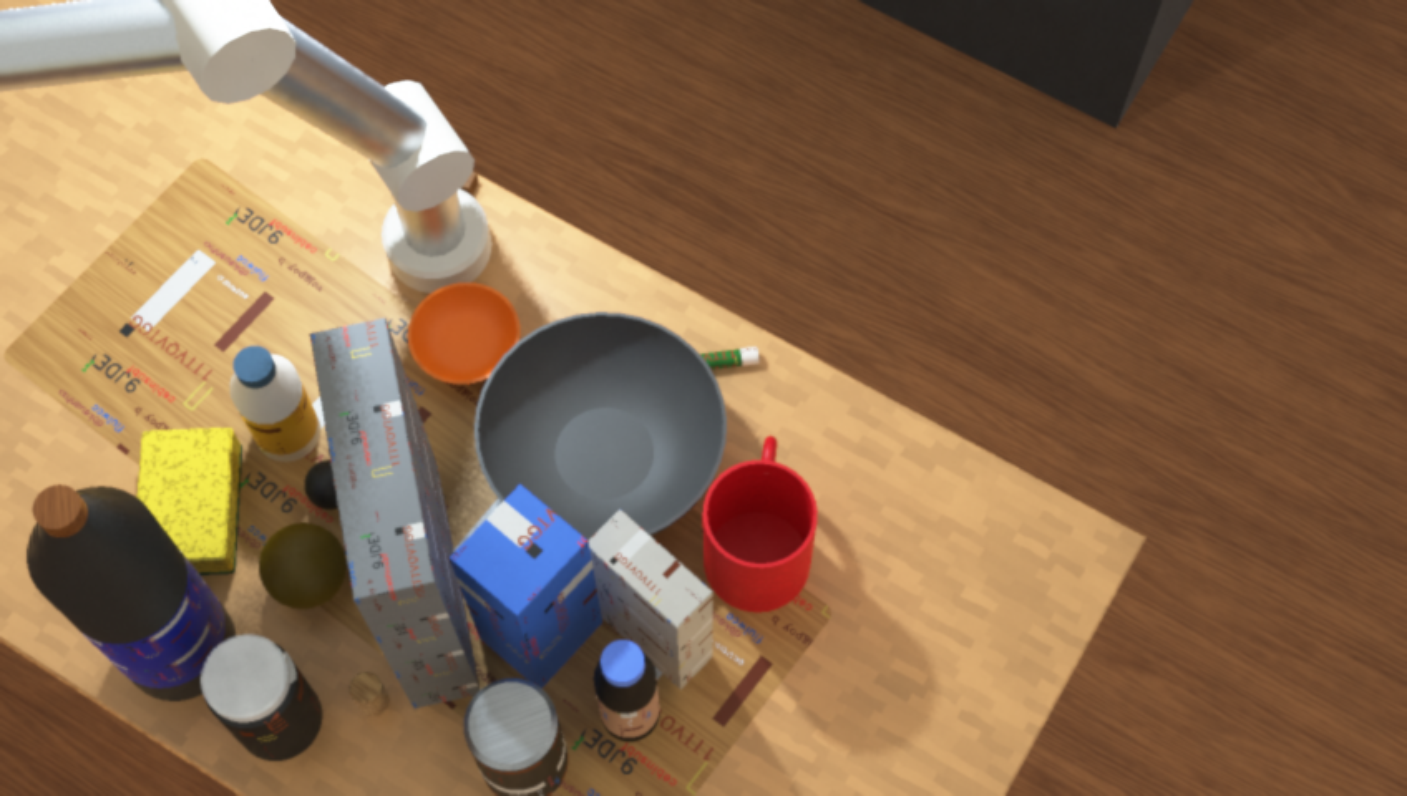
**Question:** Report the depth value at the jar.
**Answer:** 1.4 metres

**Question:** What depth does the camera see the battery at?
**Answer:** 1.6 metres

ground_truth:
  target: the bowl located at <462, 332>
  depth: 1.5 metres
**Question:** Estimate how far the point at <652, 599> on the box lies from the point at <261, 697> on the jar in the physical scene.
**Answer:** 0.3 metres

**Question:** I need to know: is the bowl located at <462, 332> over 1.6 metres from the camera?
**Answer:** no

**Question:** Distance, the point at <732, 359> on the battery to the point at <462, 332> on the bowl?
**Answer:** 0.2 metres

